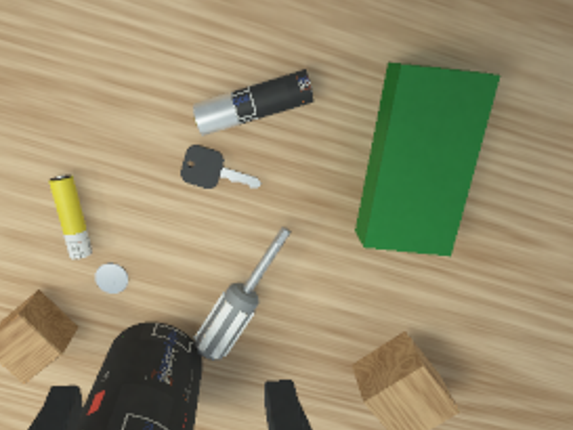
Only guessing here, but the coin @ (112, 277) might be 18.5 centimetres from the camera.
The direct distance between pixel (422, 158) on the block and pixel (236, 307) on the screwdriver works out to 13.8 centimetres.
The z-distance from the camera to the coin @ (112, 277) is 35.1 centimetres.
